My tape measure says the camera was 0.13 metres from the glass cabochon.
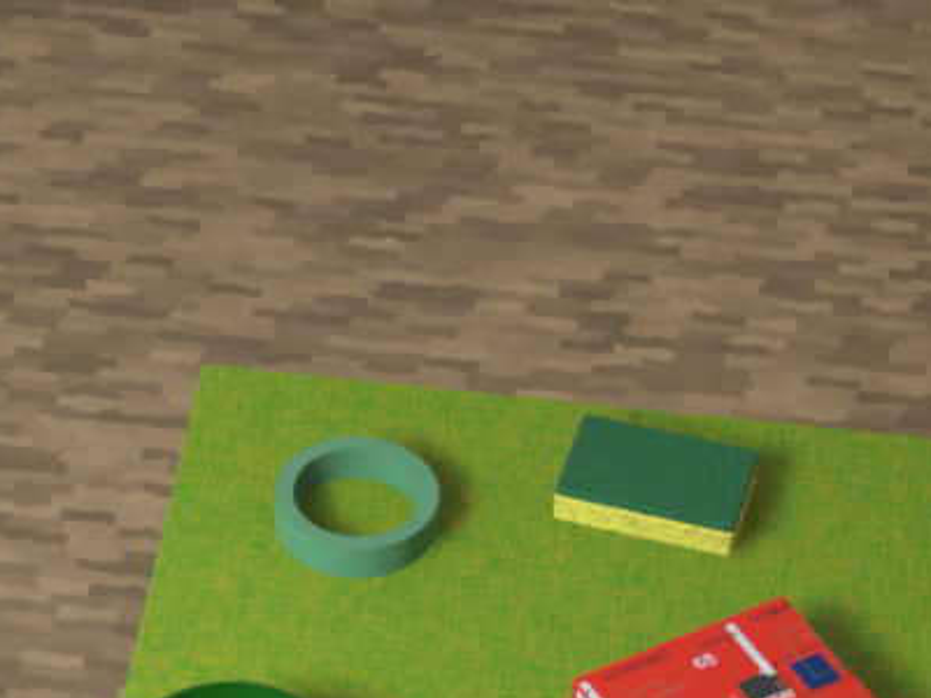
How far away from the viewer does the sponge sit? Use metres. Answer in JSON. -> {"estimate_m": 2.18}
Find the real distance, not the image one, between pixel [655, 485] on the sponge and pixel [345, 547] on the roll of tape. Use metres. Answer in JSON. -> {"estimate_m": 0.19}
